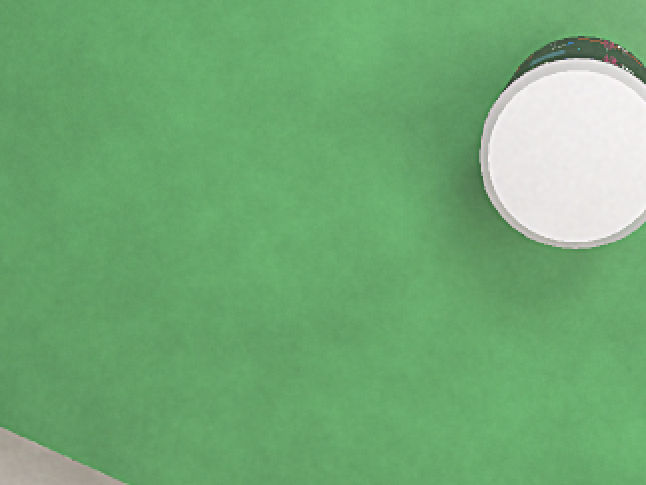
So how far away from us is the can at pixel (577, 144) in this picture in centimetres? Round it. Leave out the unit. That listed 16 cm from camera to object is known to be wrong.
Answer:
40
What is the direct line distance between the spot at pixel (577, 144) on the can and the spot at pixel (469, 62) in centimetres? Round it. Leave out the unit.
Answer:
12
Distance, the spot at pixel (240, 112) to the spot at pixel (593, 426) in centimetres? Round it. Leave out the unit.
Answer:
24
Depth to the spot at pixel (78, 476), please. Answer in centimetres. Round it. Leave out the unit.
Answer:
98
